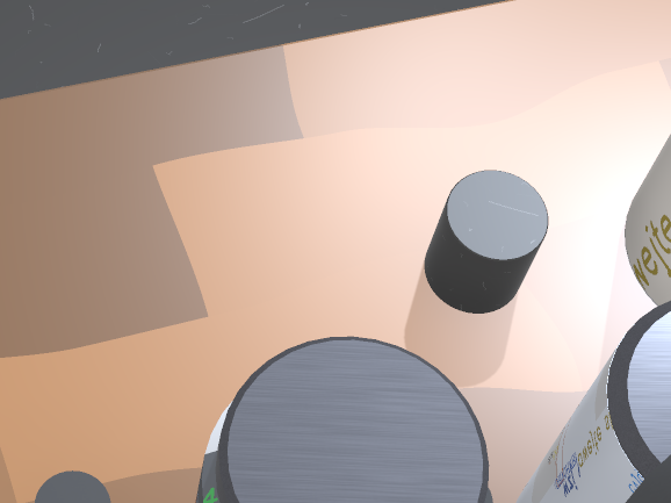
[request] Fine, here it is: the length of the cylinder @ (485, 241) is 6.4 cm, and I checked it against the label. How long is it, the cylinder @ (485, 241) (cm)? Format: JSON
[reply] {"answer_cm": 6.4}
